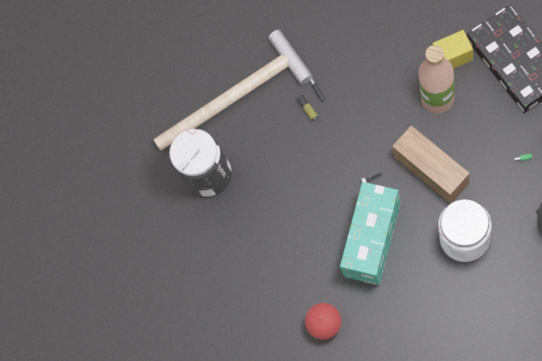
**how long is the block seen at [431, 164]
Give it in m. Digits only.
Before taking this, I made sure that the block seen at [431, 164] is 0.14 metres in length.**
0.14

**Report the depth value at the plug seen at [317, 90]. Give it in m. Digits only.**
2.49

